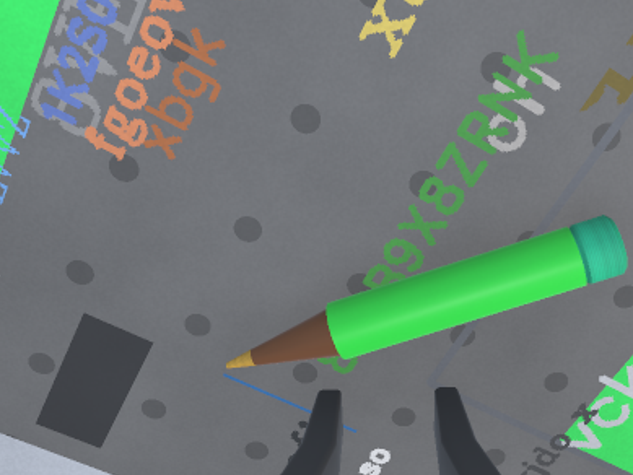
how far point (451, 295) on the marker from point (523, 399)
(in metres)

0.044m

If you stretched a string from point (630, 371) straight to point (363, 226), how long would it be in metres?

0.075m

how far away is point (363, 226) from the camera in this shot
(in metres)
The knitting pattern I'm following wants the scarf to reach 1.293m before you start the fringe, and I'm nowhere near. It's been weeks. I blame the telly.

0.141m

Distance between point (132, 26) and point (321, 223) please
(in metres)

0.052m

